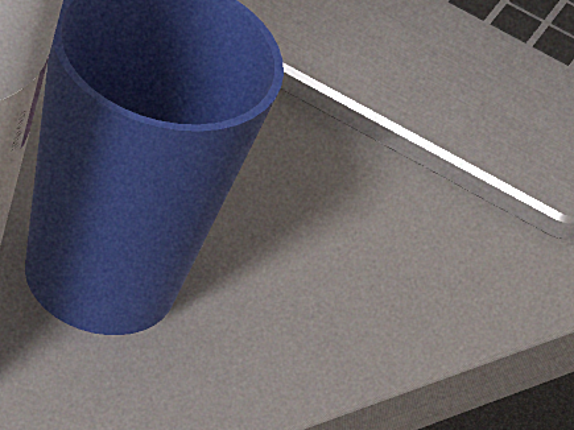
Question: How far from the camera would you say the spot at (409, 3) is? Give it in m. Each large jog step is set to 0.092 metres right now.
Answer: 1.096 m

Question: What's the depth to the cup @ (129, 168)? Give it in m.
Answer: 0.88 m

